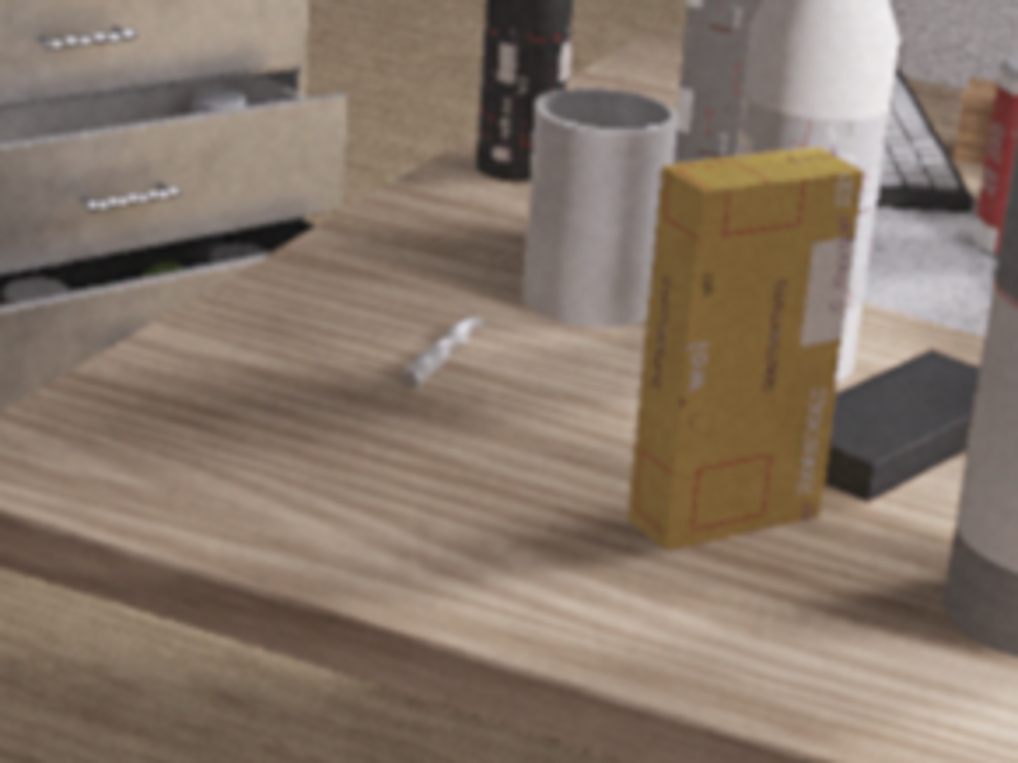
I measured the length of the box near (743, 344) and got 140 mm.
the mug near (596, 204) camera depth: 940 mm
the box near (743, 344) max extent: 140 mm
